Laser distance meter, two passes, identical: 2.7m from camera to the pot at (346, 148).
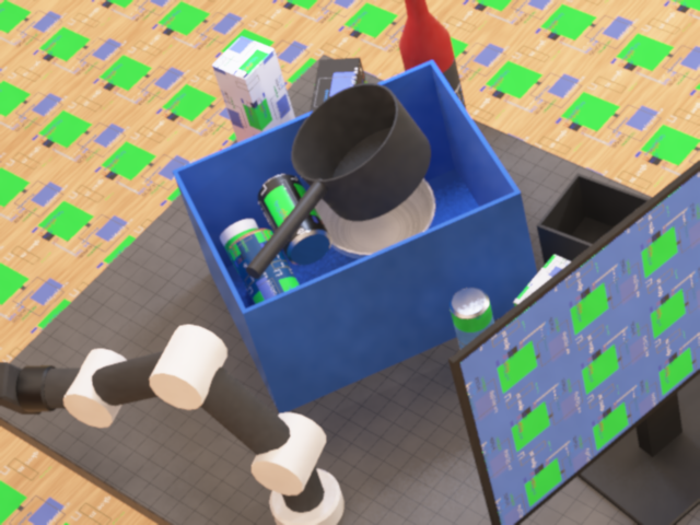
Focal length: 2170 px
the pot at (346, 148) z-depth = 2.7m
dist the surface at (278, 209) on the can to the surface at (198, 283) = 0.2m
